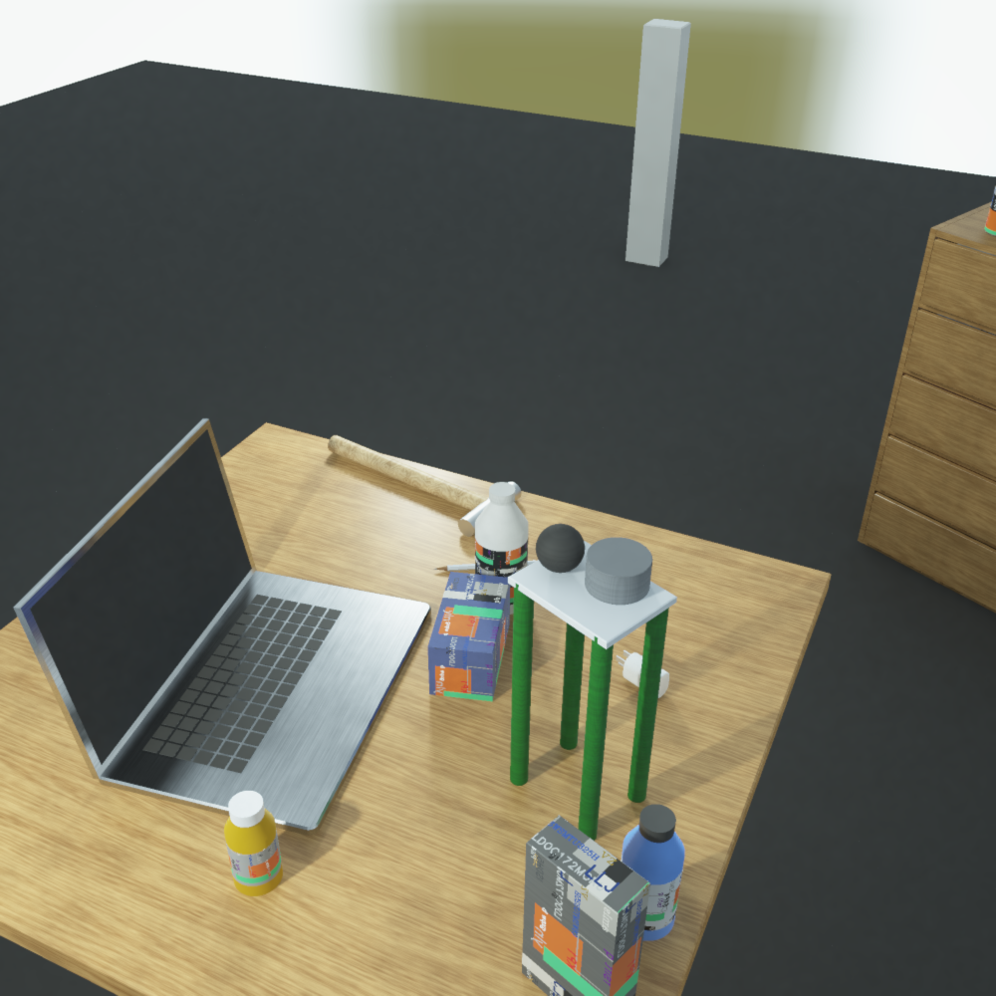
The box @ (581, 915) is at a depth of 85 centimeters.
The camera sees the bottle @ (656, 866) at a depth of 93 centimeters.
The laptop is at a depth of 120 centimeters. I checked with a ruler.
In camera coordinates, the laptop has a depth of 120 centimeters.
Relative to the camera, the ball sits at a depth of 92 centimeters.
